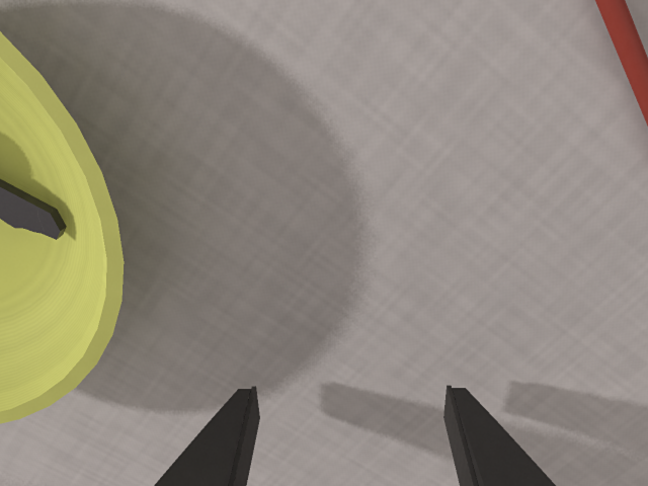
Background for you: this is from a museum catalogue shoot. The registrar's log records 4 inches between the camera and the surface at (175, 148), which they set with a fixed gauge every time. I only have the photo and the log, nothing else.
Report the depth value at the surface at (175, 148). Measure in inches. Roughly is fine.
4 inches
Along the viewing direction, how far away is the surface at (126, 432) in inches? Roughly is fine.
5 inches
